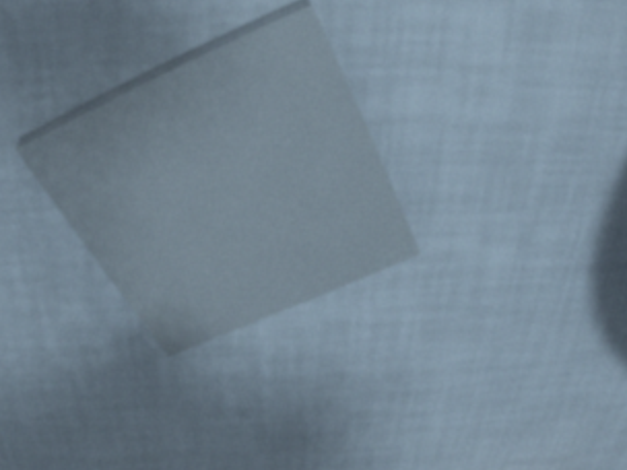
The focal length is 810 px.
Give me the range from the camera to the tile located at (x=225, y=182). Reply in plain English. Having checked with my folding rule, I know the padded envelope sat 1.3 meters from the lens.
The tile located at (x=225, y=182) is at a depth of 0.208 meters.

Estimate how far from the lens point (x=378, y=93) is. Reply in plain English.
Seen from the camera, point (x=378, y=93) lies at a depth of 0.207 meters.

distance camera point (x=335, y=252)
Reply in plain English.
In camera coordinates, point (x=335, y=252) has a depth of 0.226 meters.

